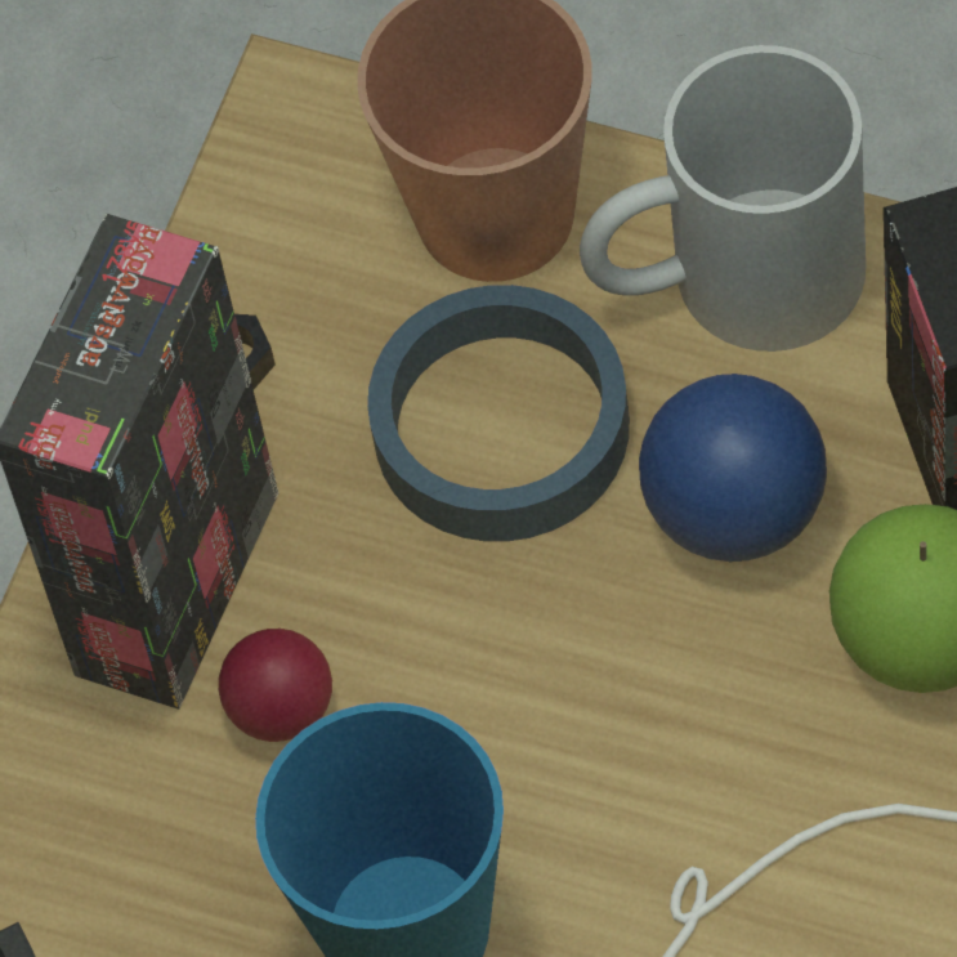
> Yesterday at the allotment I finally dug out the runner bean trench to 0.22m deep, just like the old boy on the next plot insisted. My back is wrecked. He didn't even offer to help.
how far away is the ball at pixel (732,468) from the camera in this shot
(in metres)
1.76m
